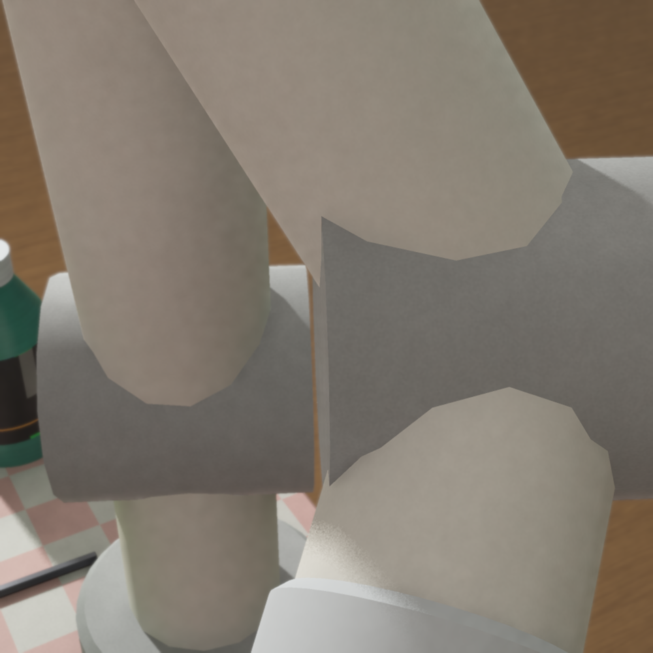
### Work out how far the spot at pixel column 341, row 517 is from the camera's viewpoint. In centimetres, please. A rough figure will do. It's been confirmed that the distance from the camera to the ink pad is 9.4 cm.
Estimated at 22 cm.

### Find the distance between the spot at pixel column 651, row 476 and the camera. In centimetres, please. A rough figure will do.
The depth is 23 cm.

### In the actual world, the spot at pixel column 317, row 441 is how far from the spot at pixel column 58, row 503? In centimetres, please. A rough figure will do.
138 cm

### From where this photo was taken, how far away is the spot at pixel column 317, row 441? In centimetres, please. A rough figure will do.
Around 190 cm.

